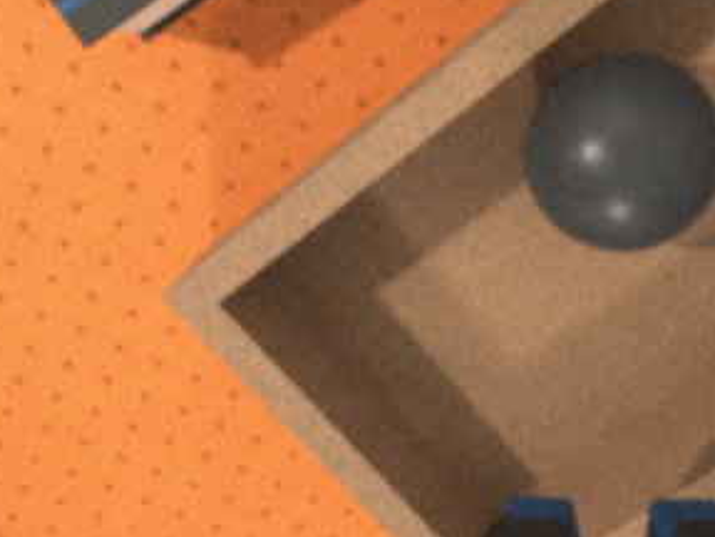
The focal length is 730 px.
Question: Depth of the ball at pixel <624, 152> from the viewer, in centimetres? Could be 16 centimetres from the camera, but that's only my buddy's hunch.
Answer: roughly 12.3cm

